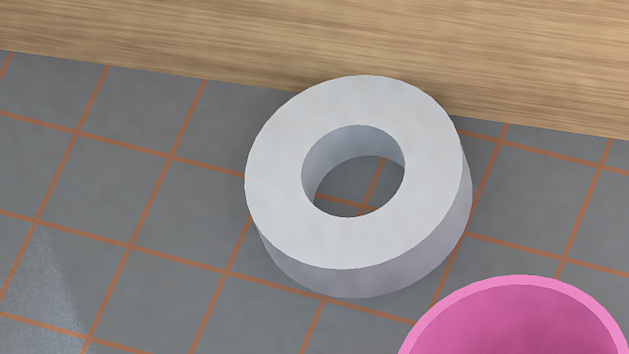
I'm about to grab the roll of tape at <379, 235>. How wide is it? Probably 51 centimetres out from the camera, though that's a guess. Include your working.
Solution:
Depth: about 108.2 cm
Opposite edges: (256, 227), (460, 146)
Span in the image = sqrt((460 - 256)^2 + (227 - 146)^2) = 219 px
Focal length: about 3600 px
True span = depth * span in the image / focal length = 108.2 * 219 / 3600 = 6.6 cm
